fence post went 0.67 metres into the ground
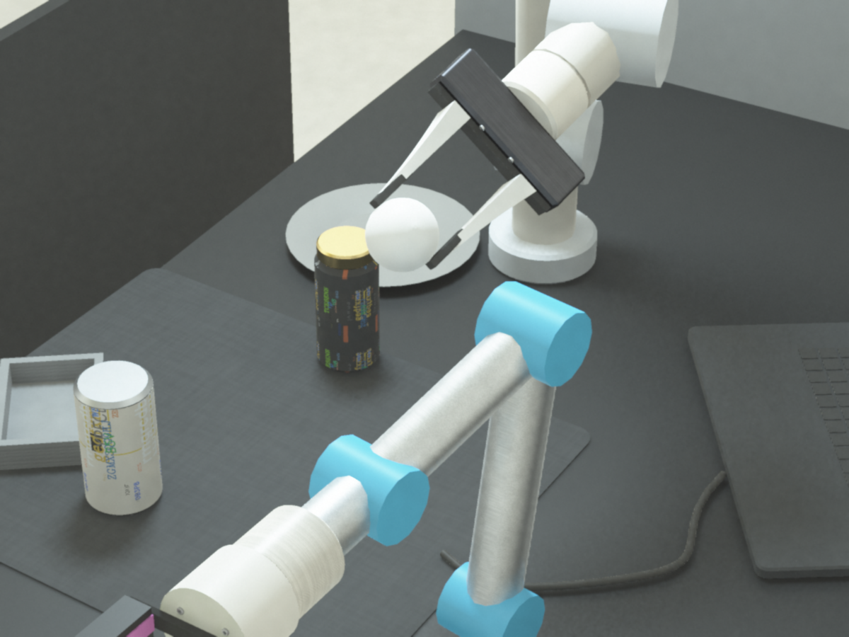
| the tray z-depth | 1.78 metres |
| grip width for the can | 0.06 metres |
